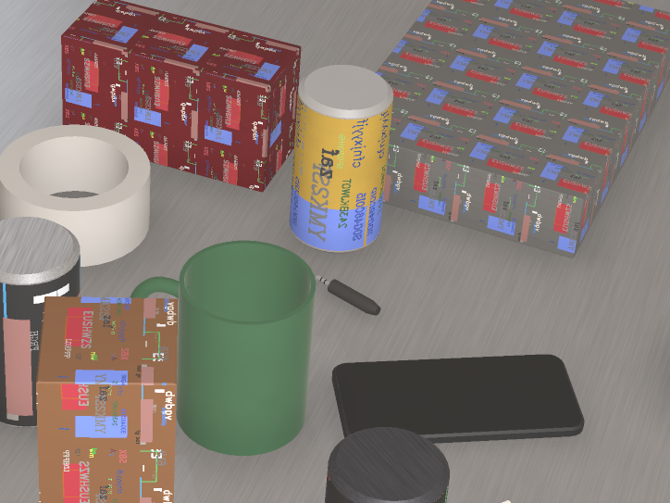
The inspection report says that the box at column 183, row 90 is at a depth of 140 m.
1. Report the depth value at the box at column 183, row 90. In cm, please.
That 140 m doesn't fit this picture. I'd estimate 144.4 centimeters.
